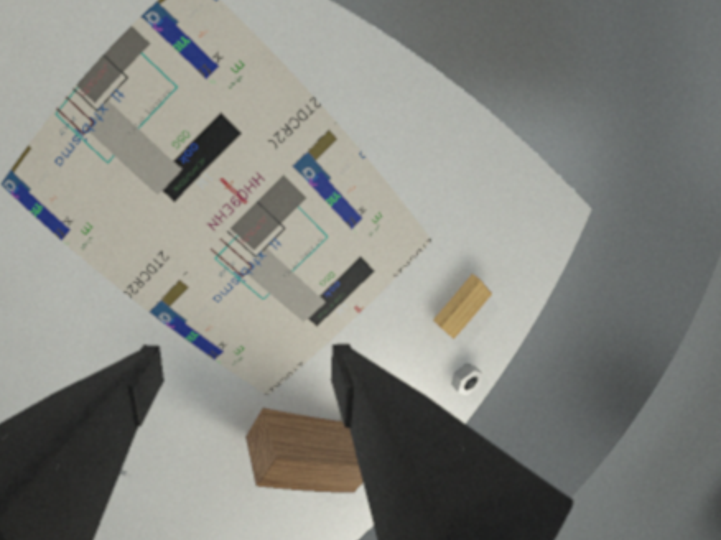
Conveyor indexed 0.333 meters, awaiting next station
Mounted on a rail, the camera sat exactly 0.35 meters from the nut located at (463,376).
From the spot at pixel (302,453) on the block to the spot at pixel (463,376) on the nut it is 0.162 meters.
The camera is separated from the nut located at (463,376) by 0.35 meters.
